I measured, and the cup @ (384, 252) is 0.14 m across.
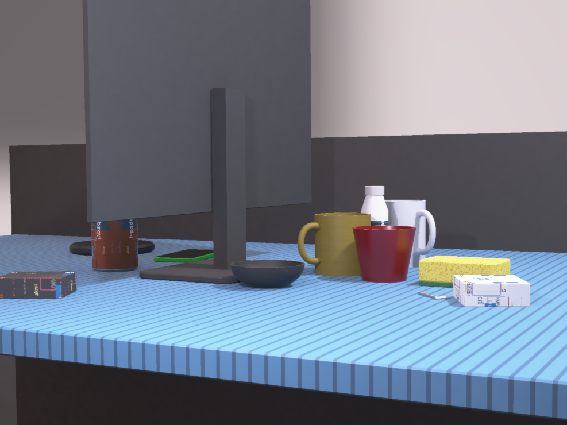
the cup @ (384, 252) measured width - 0.14 m
